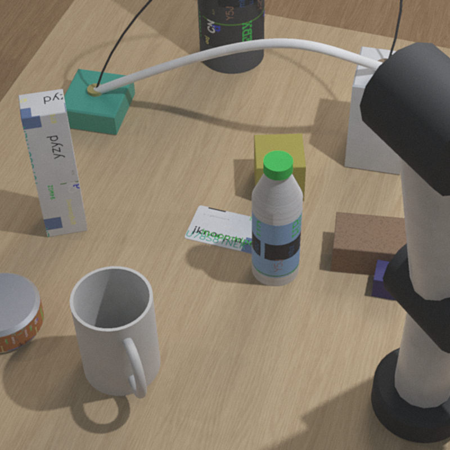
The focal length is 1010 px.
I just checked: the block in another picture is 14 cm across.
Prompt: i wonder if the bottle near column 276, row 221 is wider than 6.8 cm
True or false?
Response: false

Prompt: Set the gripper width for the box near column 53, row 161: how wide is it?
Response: 4.6 cm

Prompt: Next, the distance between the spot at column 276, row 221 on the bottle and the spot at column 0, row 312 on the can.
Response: 29.8 cm

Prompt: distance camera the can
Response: 103.5 cm

